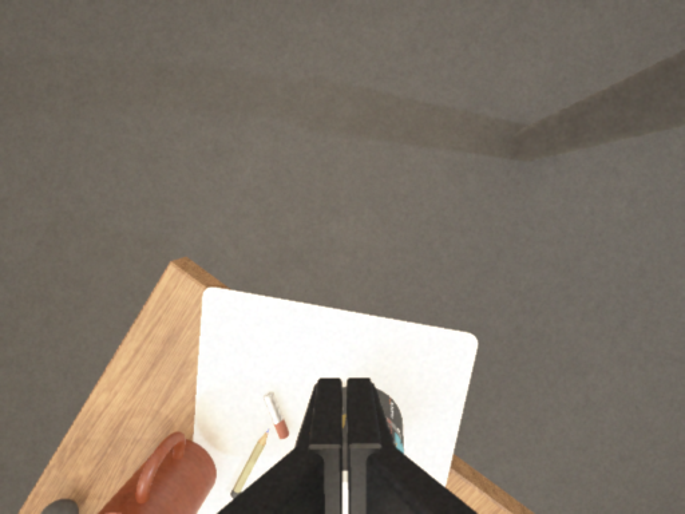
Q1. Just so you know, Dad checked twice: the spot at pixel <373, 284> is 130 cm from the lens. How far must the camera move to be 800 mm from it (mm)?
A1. 500 mm

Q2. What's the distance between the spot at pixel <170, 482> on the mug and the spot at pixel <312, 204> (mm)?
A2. 1002 mm

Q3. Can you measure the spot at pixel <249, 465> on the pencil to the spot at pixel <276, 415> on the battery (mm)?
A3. 76 mm

